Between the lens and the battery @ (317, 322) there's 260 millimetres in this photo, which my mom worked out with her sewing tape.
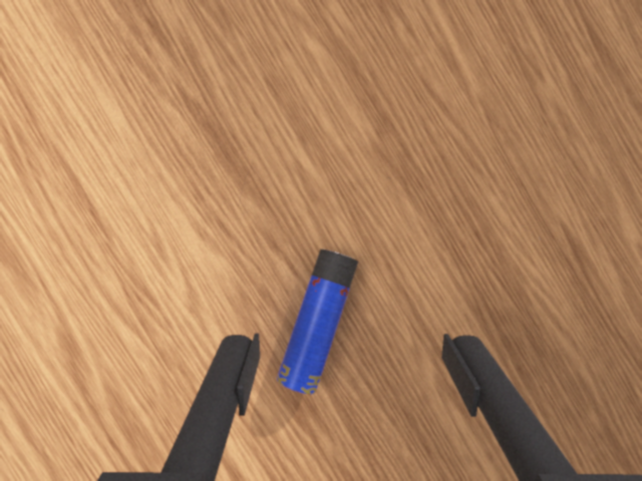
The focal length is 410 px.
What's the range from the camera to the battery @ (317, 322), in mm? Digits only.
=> 260
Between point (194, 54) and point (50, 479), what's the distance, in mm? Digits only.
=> 294
